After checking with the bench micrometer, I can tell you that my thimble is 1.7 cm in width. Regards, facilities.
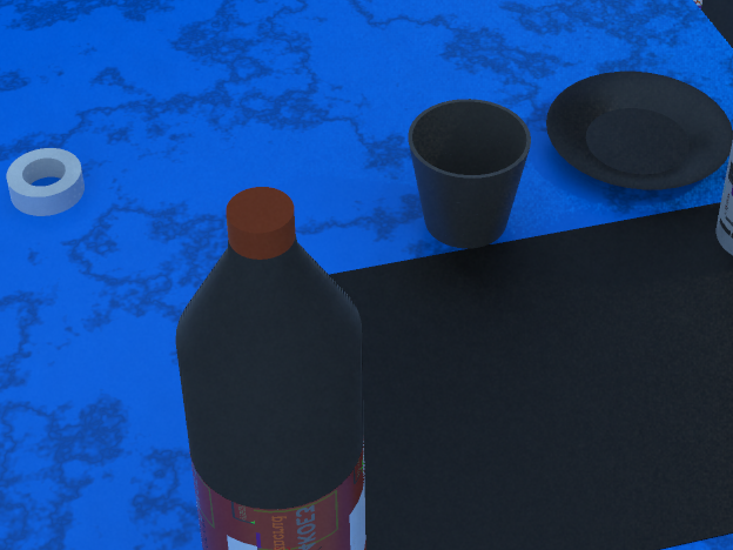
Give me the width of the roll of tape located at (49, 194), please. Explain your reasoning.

Distance ≈ 112.2 cm
Edges: (10, 189), (81, 174)
Size in the image = sqrt((81 - 10)^2 + (189 - 174)^2) = 73 px
Focal length ≈ 1520 px
Actual size = distance * size in the image / focal length = 112.2 * 73 / 1520 = 5.4 cm
